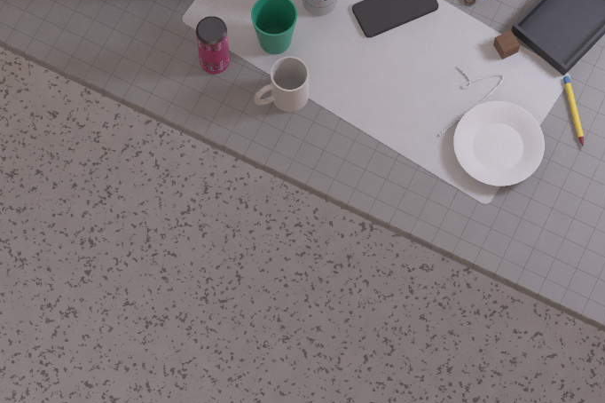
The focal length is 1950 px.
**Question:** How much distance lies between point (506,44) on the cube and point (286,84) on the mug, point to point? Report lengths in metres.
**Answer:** approx. 0.39 meters

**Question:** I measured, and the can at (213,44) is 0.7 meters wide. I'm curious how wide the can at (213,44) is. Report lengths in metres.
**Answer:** About 0.05 meters, going by the photo. Is 0.7 meters a typo?

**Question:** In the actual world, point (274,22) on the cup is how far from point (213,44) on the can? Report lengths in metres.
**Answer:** approx. 0.18 meters

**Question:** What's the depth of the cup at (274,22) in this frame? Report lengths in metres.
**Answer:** approx. 3.44 meters

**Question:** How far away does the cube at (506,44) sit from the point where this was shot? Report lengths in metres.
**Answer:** approx. 3.41 meters

